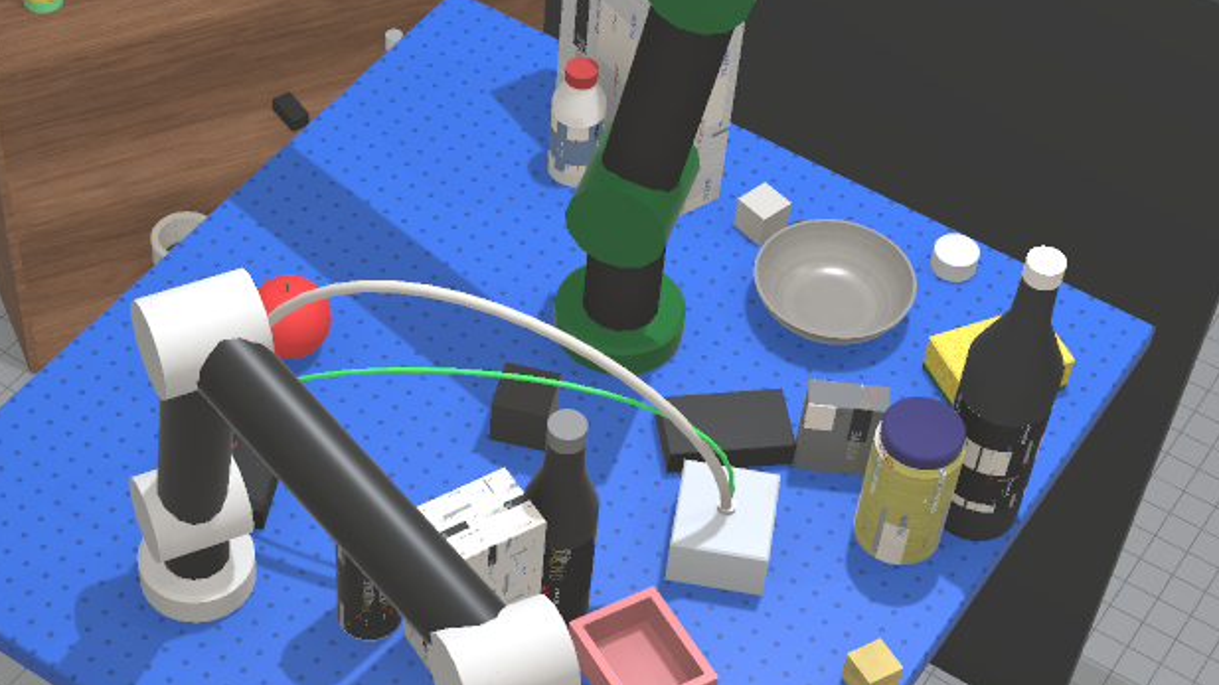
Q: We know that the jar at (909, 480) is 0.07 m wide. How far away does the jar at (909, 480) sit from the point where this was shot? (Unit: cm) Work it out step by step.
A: Physical span ≈ 7.0 cm (given)
Opposite edges: (865, 467), (952, 492)
Span in the image = √((952 - 865)² + (492 - 467)²) = 91 px
Focal length ≈ 2440 px
Distance from the camera = focal length × physical span / span in the image = 2440 × 7.0 / 91 = 187.7 cm
